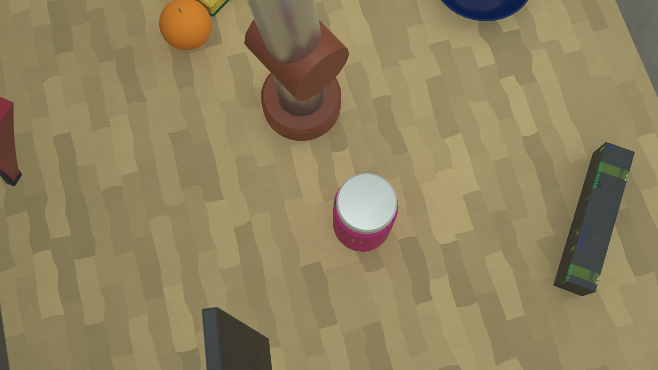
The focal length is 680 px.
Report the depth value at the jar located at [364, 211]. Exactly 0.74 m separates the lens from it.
0.74 m
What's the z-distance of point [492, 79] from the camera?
approx. 0.905 m
